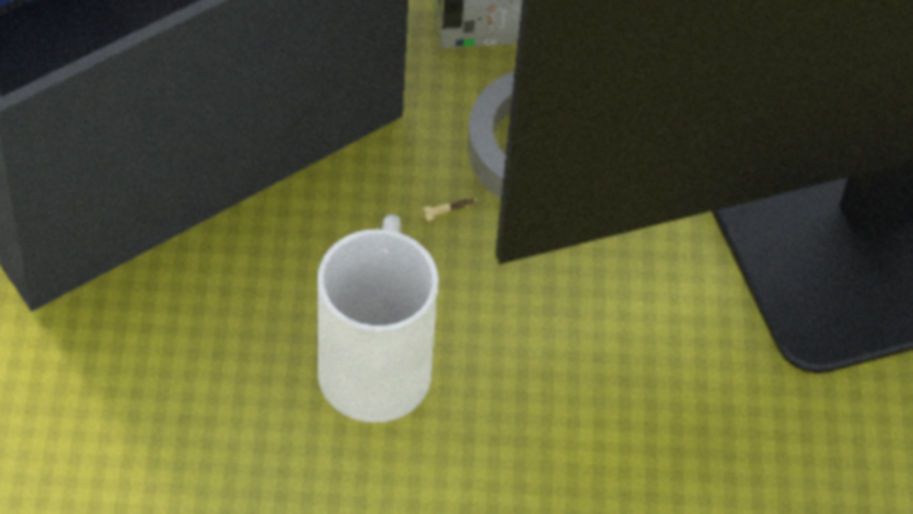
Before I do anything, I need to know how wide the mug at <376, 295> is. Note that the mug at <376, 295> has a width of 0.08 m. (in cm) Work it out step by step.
Physical span = 8.0 cm (given)
Answer: 8.0 cm
